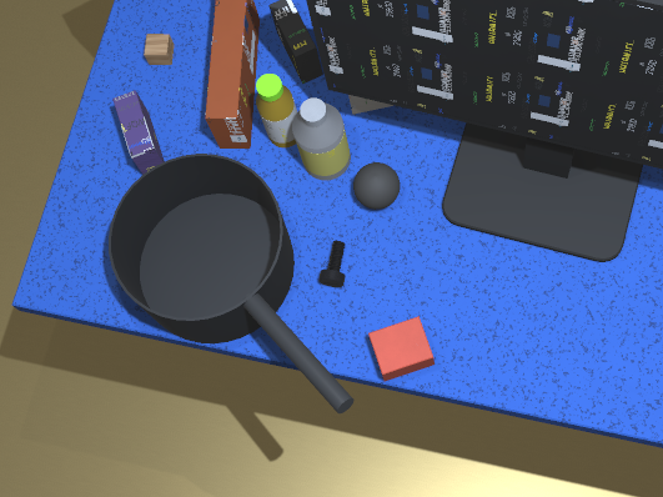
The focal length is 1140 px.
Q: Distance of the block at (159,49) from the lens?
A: approx. 146.5 centimetres
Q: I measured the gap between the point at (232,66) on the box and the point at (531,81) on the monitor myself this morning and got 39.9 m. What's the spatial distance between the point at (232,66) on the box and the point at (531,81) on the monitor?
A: That 39.9 m doesn't fit this picture. I'd estimate 39.9 centimetres.
